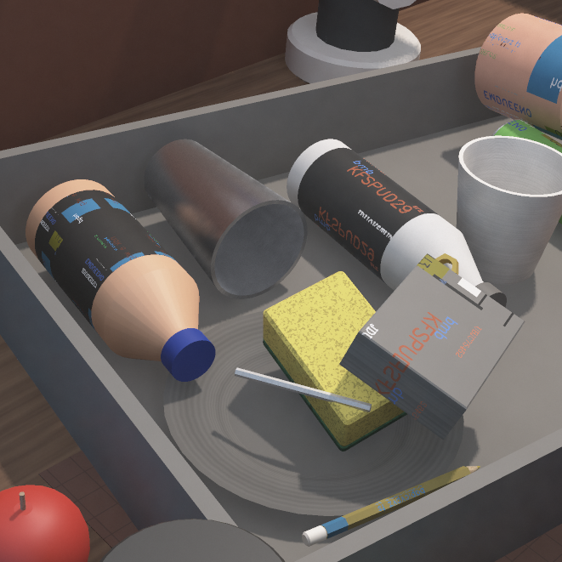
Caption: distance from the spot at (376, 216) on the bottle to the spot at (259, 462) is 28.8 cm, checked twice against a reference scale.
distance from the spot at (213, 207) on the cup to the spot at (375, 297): 18.1 cm
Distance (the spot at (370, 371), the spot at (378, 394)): 3.4 cm
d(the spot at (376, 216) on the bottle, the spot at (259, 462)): 28.8 cm
